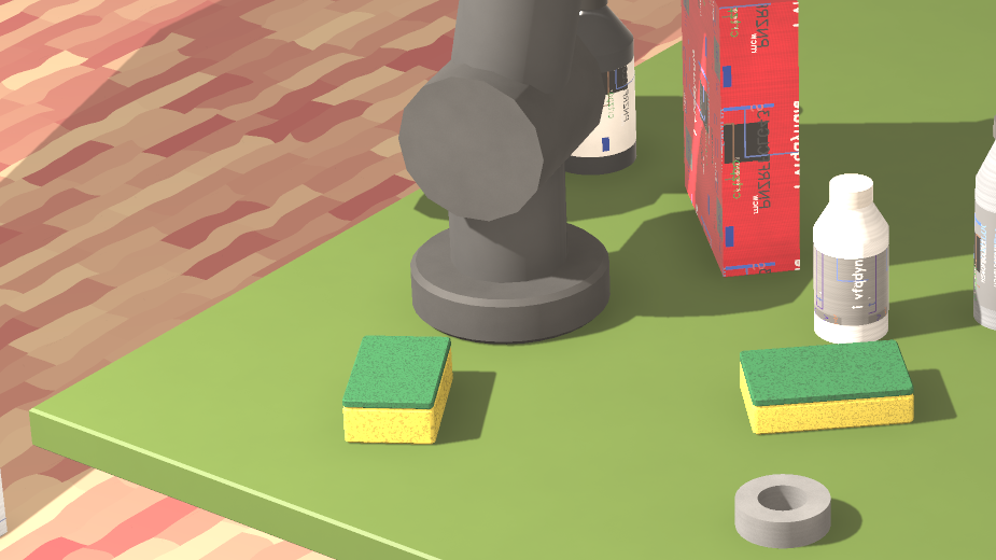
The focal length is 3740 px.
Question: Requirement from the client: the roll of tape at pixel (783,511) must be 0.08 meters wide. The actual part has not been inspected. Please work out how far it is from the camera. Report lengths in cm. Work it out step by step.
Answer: Actual size ≈ 6.0 cm
Opposite edges: (734, 511), (830, 511)
Size in pixels = 830 − 734 = 96 px
Depth = focal length × actual size / size in pixels = 3740 × 6.0 / 96 = 233.8 cm
